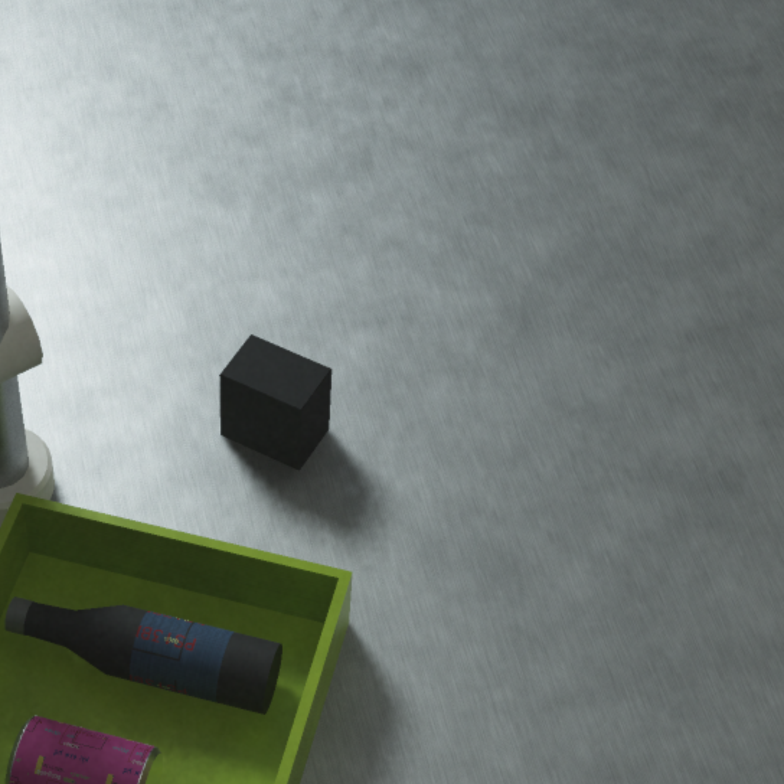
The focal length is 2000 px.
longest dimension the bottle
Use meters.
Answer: 0.24
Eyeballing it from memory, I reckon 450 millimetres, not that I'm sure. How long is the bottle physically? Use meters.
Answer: 0.24
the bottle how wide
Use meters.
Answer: 0.06
